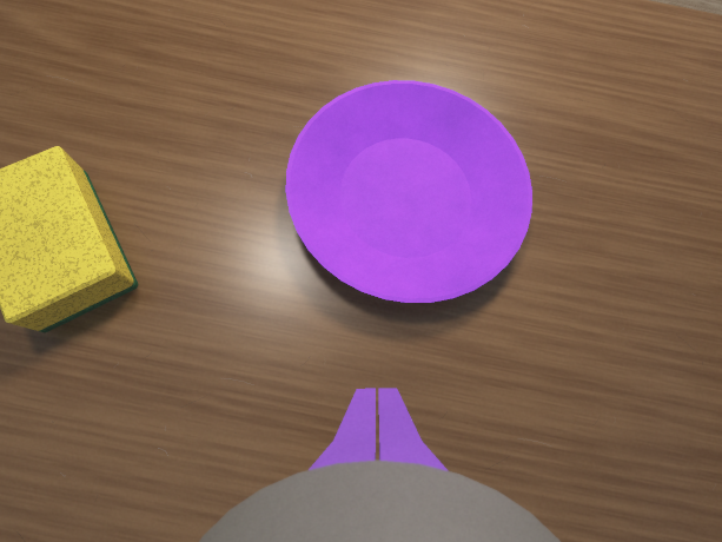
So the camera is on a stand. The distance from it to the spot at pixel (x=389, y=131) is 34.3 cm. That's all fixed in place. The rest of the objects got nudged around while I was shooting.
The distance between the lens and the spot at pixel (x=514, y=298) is 31.4 cm.
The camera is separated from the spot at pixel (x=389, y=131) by 34.3 cm.
